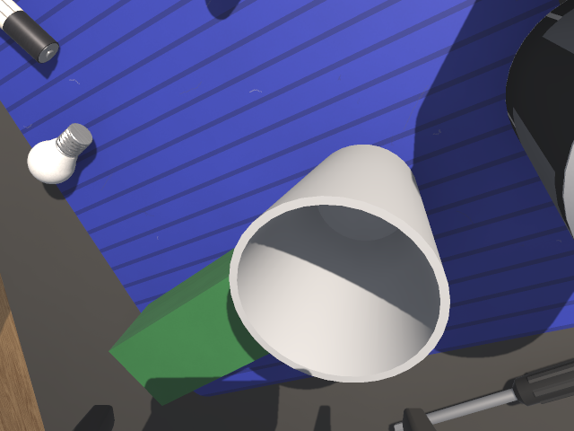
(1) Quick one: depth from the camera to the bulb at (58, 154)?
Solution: Approximately 259 millimeters.
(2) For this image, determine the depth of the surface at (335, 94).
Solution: About 227 millimeters from the camera.
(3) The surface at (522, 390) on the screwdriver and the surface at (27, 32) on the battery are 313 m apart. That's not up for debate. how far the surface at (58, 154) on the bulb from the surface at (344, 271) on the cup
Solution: It comes to 163 millimeters.
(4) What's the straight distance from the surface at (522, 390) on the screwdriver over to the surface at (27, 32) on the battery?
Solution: About 313 millimeters, going by the photo. Is 313 m a typo?
